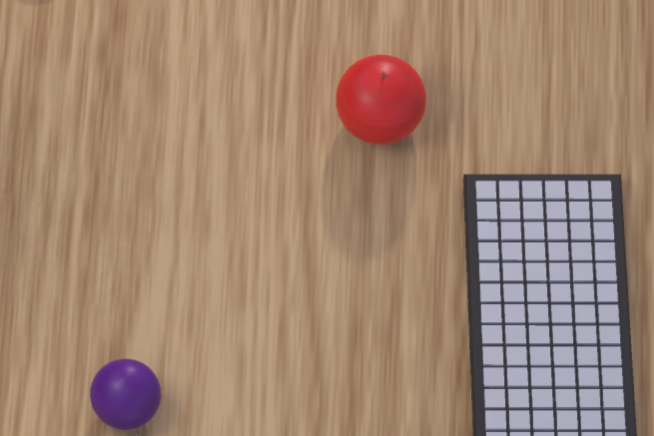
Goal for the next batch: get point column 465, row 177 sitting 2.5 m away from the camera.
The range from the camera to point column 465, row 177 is 3.13 m.
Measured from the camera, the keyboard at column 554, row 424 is 3.03 m away.
